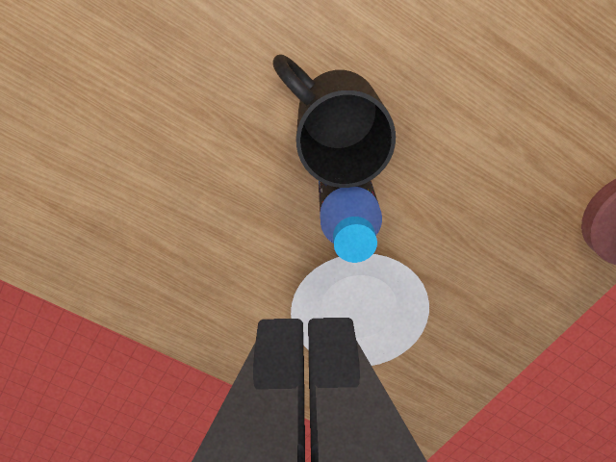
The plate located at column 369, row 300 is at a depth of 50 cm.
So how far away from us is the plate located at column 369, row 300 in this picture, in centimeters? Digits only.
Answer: 50
